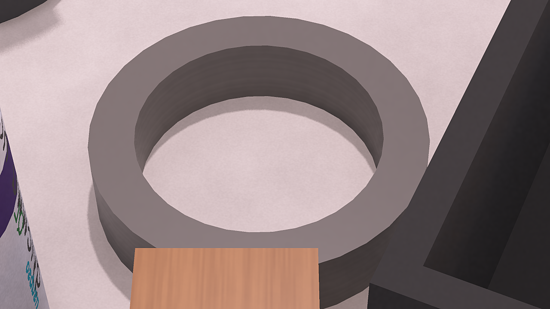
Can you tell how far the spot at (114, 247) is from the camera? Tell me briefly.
I'd estimate 15.2 in.
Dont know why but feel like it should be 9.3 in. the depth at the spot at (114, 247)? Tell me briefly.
It's 15.2 in away.
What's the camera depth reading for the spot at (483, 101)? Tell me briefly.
It's roughly 10.5 in from the lens.
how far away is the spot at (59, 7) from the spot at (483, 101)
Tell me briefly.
9.2 in or so.
